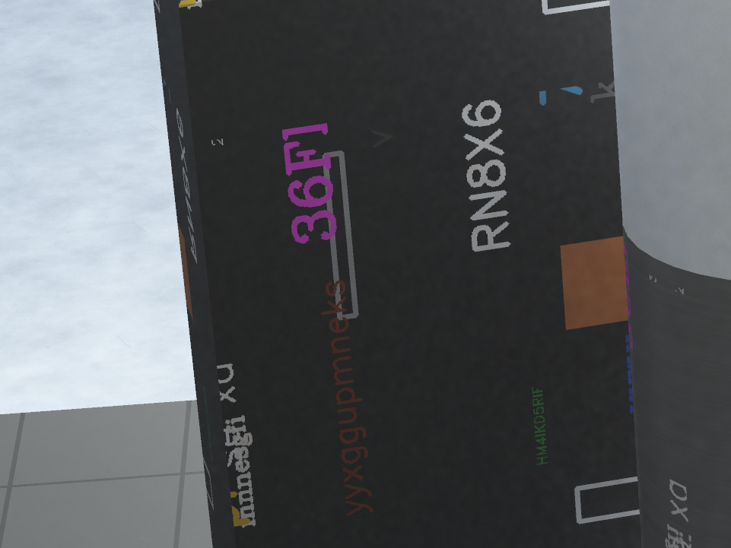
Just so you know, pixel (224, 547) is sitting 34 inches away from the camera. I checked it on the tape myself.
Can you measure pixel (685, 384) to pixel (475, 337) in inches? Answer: 3.5
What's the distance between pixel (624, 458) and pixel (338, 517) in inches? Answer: 2.5
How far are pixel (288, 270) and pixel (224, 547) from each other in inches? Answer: 3.1
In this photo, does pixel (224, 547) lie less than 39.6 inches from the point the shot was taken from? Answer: Yes
